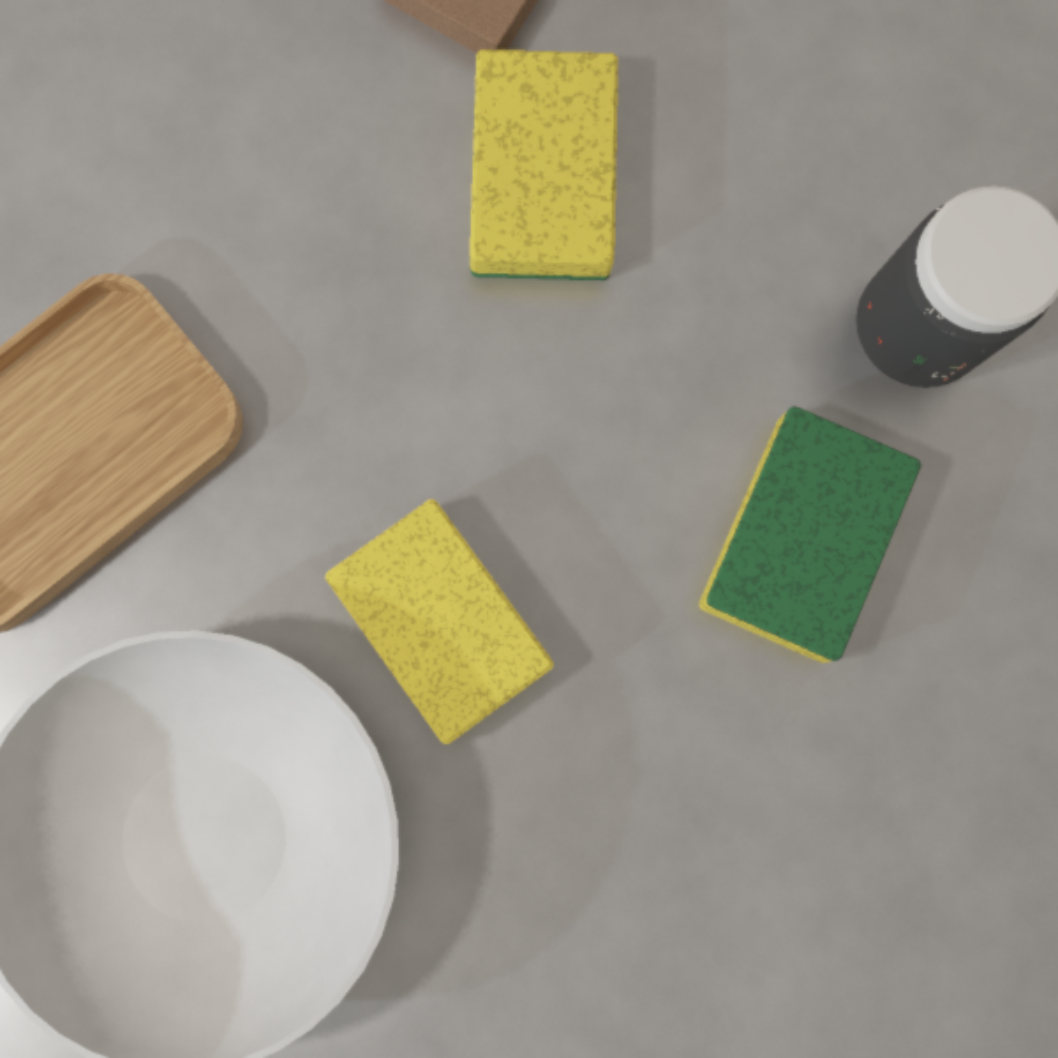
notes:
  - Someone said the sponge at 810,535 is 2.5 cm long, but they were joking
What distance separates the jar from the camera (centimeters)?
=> Approximately 58.4 cm.
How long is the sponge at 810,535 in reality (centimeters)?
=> It measures roughly 10.3 cm.
